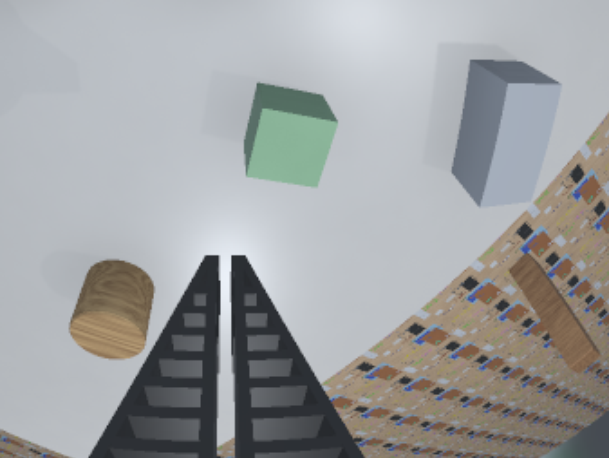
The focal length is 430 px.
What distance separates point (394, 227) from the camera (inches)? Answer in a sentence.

The distance from the camera to point (394, 227) is 12.8 in.

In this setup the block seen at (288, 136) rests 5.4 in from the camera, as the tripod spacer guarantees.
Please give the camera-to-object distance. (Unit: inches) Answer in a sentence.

The camera sees the block seen at (288, 136) at a depth of 5.4 in.

